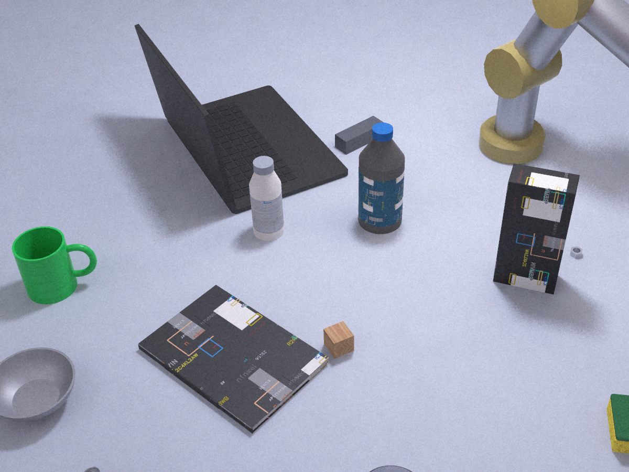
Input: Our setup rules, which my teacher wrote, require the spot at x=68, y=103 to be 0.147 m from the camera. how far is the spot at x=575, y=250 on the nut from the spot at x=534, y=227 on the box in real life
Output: approx. 0.162 m
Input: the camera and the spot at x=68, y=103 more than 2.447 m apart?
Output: no
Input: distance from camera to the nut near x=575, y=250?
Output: approx. 1.278 m
